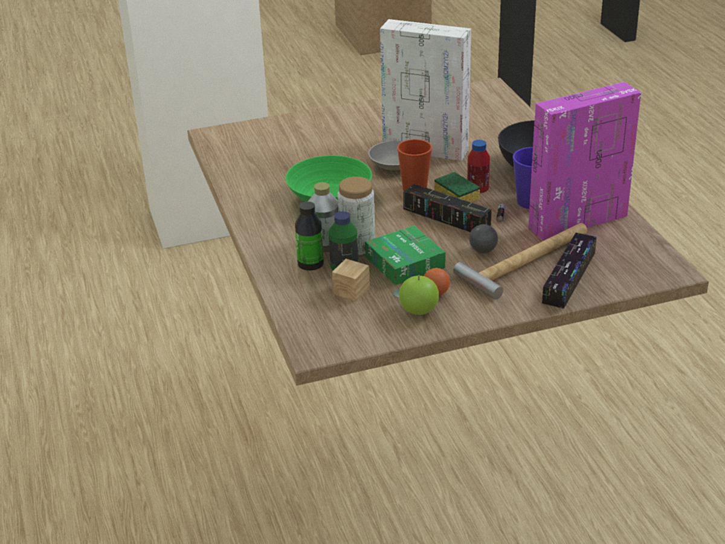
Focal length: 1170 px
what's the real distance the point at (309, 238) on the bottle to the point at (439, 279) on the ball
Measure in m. roughly 0.27 m
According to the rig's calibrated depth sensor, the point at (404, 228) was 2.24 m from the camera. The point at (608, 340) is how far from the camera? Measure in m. roughly 3.36 m
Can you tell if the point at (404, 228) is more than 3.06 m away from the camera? no
